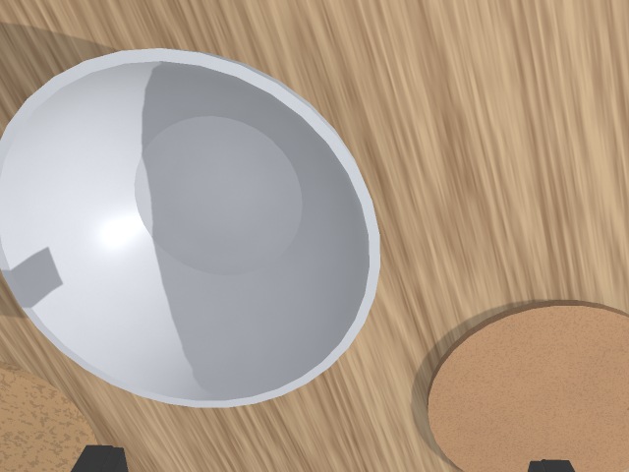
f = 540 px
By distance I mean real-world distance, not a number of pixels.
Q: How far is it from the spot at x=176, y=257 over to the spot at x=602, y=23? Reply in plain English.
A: The spot at x=176, y=257 and the spot at x=602, y=23 are 16.3 cm apart.
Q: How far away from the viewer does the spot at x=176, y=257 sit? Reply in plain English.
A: Along the camera's viewing axis, the spot at x=176, y=257 is 20.5 cm out.
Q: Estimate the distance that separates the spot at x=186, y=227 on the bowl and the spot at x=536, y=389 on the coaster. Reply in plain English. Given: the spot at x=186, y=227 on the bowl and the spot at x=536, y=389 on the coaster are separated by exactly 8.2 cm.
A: The segment joining the spot at x=186, y=227 on the bowl and the spot at x=536, y=389 on the coaster has a length of 8.2 cm.
